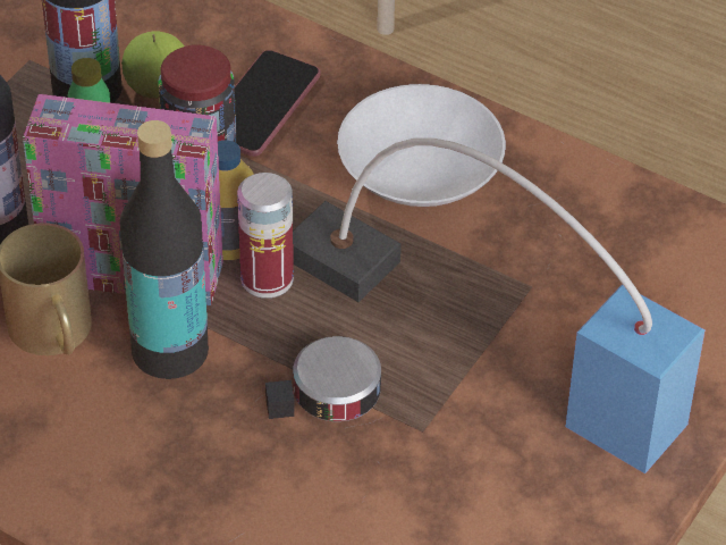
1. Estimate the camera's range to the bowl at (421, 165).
About 2.53 metres.
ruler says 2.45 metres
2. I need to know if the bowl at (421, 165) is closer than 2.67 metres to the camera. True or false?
True.
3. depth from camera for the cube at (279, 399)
About 2.22 metres.
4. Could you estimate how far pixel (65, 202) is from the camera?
About 2.25 metres.
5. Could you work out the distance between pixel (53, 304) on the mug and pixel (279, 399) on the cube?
About 0.23 metres.
